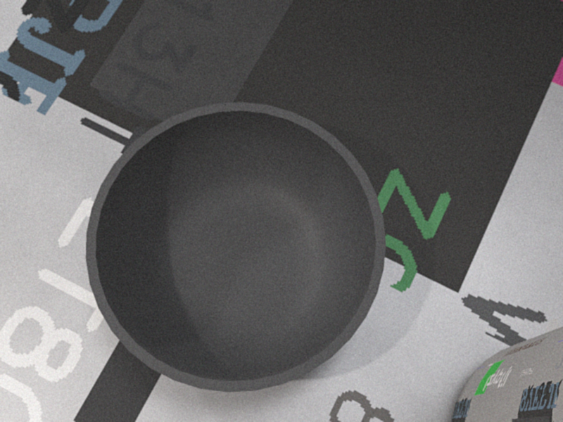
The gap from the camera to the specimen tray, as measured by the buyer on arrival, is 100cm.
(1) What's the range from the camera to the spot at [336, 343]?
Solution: The depth is 20.7cm.
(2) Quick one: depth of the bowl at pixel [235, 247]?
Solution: 24.3cm or so.
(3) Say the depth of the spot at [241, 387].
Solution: The camera is 20.3cm from the spot at [241, 387].
